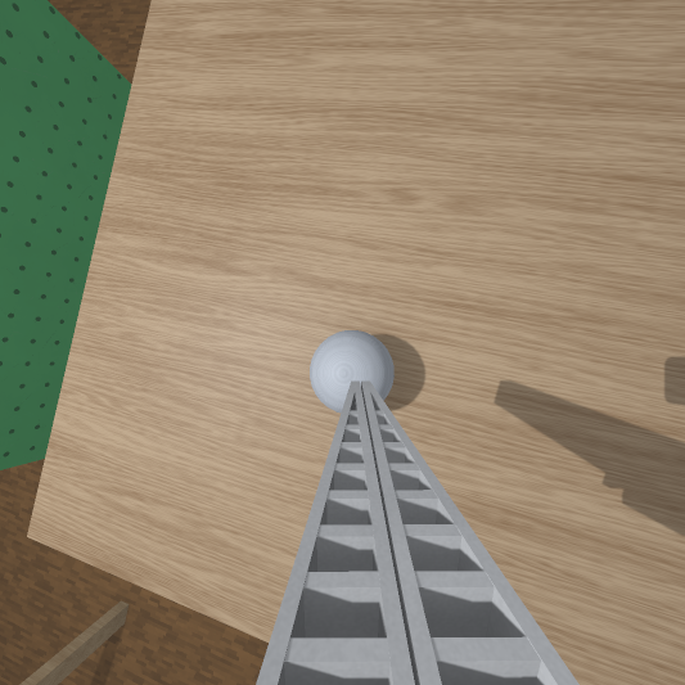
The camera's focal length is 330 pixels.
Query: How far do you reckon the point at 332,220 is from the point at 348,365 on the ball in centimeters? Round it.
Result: About 15 cm.
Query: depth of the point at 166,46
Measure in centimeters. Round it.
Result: About 36 cm.
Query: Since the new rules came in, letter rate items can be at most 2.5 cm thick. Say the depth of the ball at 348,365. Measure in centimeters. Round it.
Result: About 23 cm.
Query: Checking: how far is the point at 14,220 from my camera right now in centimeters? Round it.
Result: About 44 cm.
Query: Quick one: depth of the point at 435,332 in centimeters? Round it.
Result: About 28 cm.
